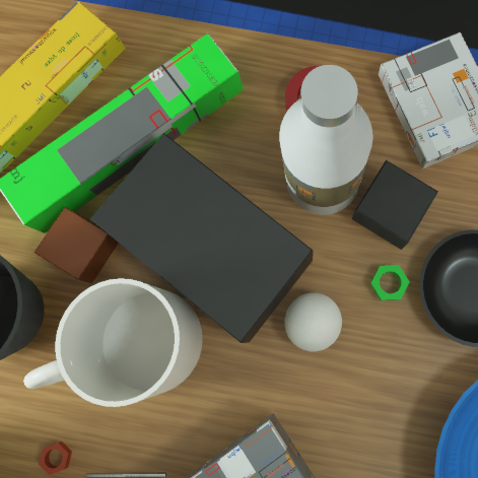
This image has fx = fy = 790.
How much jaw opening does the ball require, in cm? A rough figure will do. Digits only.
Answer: 4
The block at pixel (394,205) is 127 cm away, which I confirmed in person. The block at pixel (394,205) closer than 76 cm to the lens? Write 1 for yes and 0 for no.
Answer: 0
